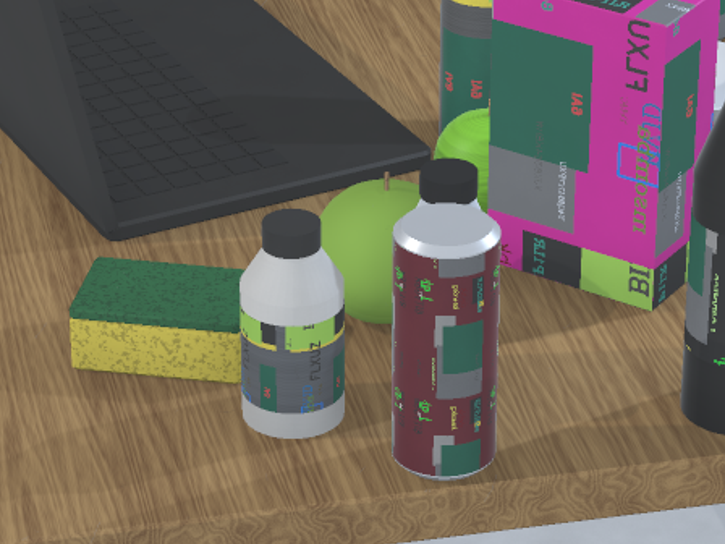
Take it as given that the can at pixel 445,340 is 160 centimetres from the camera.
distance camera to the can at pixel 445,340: 160 centimetres.
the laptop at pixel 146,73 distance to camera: 205 centimetres.
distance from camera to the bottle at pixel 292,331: 165 centimetres.
